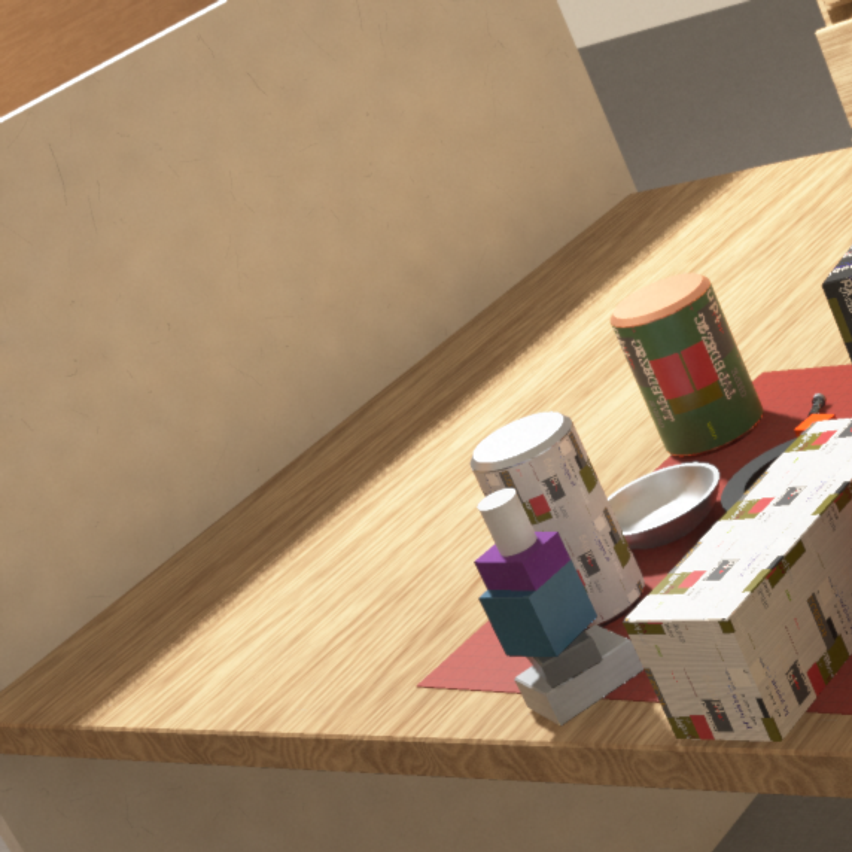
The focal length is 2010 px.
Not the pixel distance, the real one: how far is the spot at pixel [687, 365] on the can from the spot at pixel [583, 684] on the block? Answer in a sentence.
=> The straight-line distance between the spot at pixel [687, 365] on the can and the spot at pixel [583, 684] on the block is 31.1 cm.
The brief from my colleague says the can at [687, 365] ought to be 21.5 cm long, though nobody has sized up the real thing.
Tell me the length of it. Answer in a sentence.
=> The span of the can at [687, 365] along its longest direction is 12.5 cm.
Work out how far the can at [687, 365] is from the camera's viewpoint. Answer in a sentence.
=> Along the camera's viewing axis, the can at [687, 365] is 135.1 cm out.
